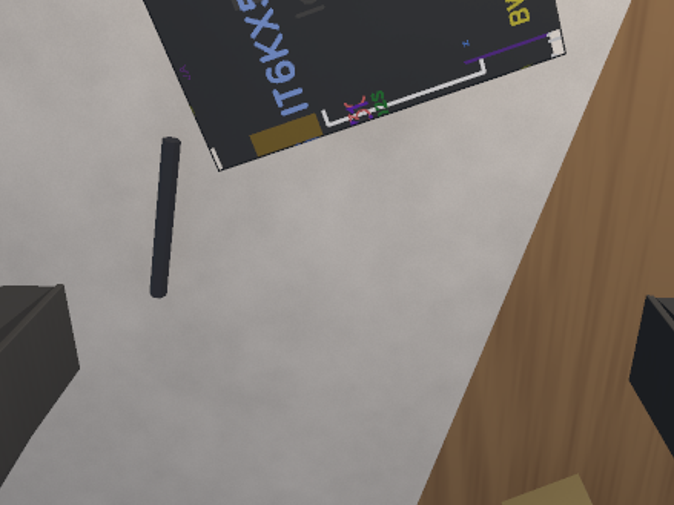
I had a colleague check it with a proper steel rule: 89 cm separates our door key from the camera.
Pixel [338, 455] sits 34.9 cm from the camera.
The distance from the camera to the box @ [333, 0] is 19 cm.
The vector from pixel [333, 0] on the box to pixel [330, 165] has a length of 10.2 cm.
